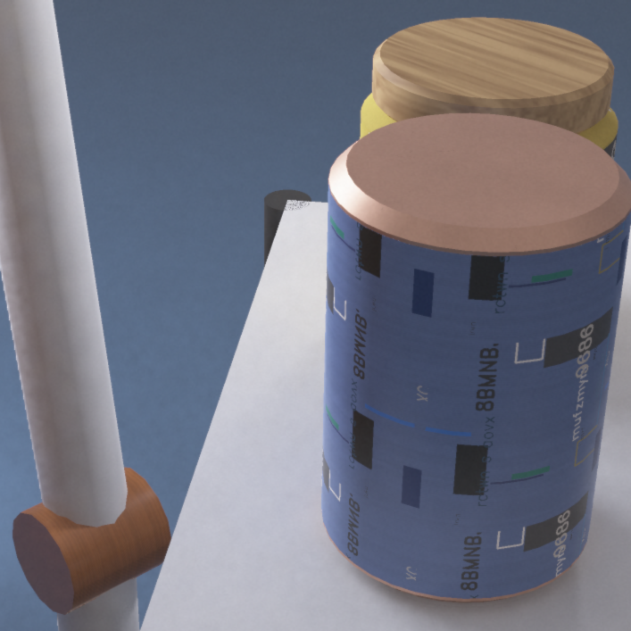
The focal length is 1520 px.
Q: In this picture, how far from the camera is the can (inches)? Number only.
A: 13.9
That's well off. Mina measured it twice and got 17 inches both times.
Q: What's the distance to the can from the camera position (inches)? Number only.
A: 17
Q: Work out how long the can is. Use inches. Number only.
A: 6.1
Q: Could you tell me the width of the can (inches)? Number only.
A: 3.4
